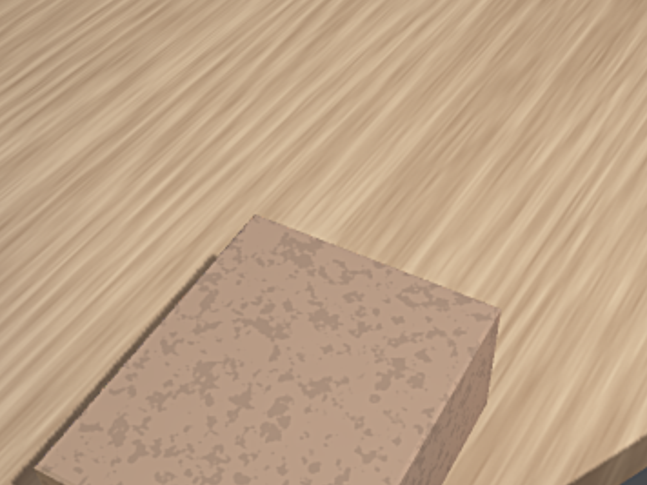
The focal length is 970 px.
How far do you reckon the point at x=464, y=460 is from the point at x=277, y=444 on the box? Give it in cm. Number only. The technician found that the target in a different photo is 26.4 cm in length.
6.1
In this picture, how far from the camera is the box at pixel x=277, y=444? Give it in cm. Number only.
19.5
